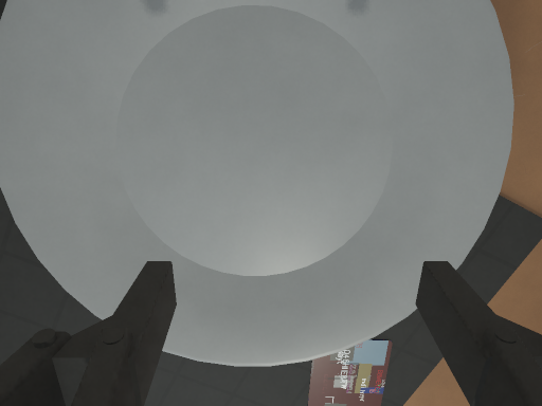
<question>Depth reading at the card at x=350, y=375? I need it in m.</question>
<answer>0.283</answer>
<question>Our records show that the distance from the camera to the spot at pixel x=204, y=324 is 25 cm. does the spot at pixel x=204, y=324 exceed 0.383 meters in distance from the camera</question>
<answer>No.</answer>
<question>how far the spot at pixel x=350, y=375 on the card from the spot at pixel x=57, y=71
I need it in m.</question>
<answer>0.265</answer>
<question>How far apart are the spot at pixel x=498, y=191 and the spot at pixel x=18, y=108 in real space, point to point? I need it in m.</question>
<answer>0.251</answer>
